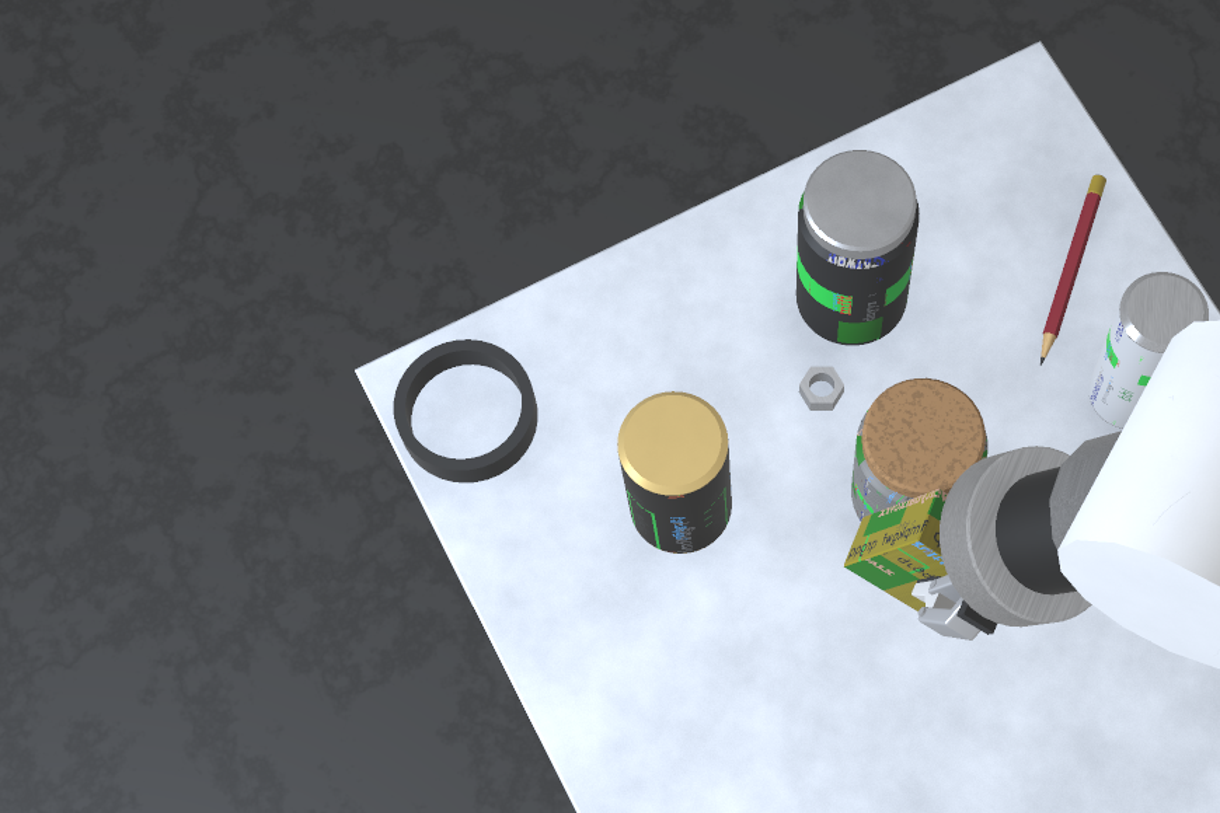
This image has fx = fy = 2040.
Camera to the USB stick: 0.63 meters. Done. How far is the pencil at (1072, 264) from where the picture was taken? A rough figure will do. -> 1.4 meters
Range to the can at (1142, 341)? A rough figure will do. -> 1.2 meters
